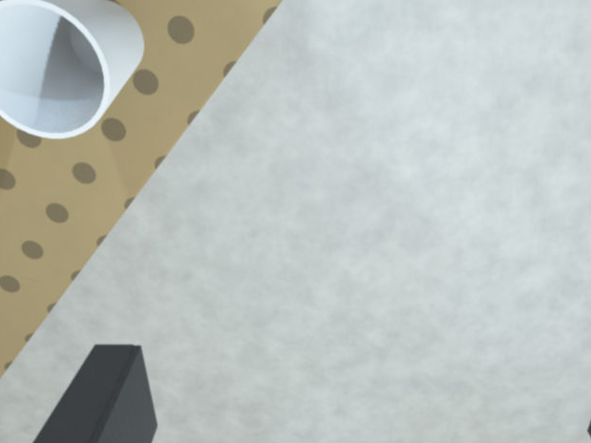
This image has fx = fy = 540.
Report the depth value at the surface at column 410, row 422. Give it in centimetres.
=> 142.1 centimetres.
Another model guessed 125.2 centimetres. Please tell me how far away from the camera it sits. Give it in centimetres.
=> 142.1 centimetres.
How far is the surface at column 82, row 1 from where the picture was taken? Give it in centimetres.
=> 32.7 centimetres.
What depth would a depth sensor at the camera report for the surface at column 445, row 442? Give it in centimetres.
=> 145.1 centimetres.
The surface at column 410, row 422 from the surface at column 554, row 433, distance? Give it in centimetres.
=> 39.1 centimetres.
